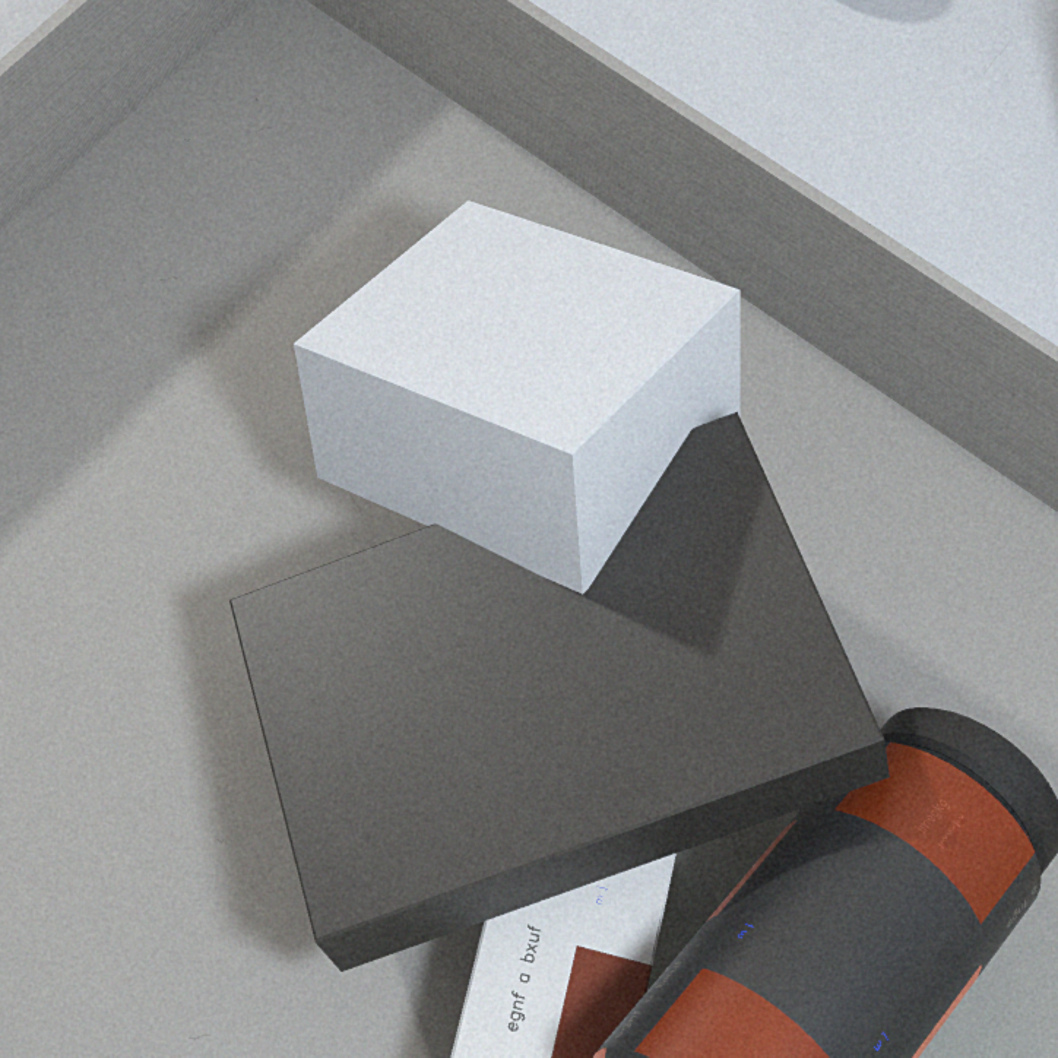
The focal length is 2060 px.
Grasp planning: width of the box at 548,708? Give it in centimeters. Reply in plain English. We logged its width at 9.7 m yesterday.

It looks closer to 9.7 centimeters, so I'd double-check that 9.7 m.

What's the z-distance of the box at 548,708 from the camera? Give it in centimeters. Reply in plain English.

I'd estimate 56.5 centimeters.

